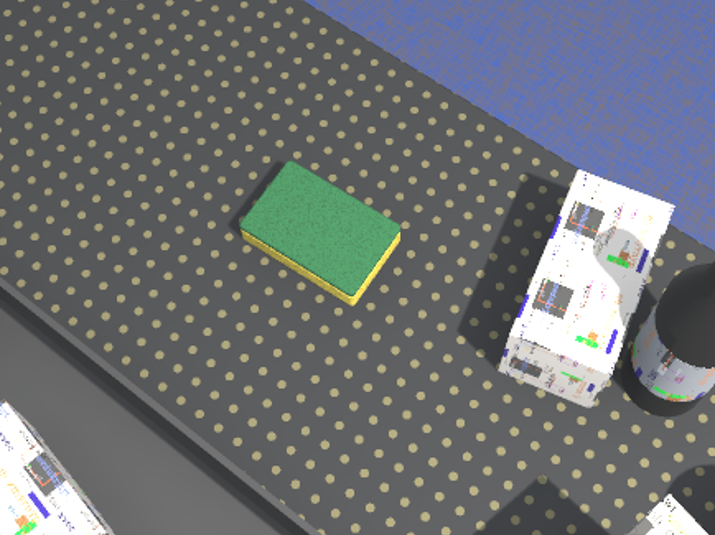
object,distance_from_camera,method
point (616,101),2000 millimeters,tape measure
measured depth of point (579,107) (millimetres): 1996
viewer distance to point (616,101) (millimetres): 2000
